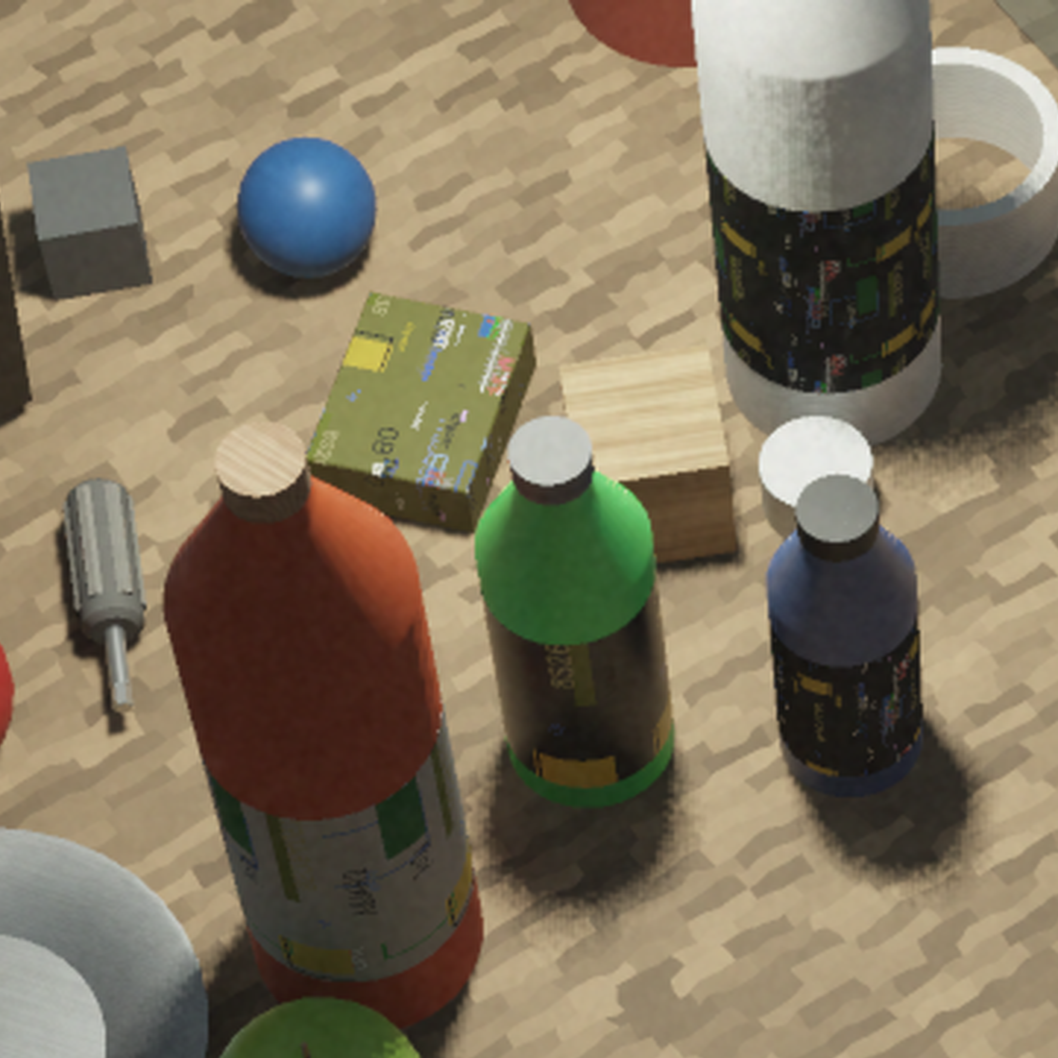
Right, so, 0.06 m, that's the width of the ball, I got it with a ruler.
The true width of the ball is 0.06 m.
